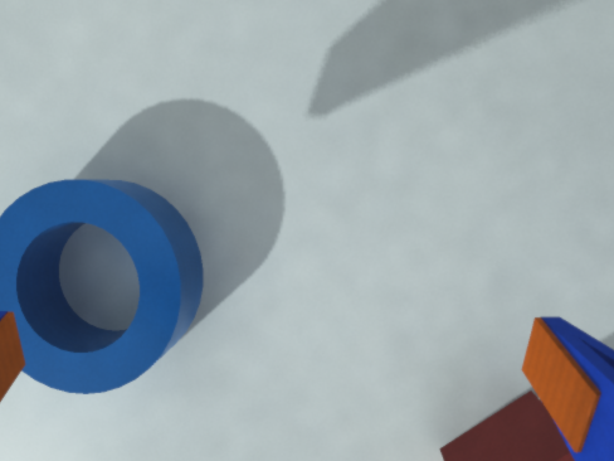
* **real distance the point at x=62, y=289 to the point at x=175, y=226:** 4.3 centimeters
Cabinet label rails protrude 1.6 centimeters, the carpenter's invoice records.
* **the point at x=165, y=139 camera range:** 13.5 centimeters
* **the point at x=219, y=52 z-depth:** 13.2 centimeters
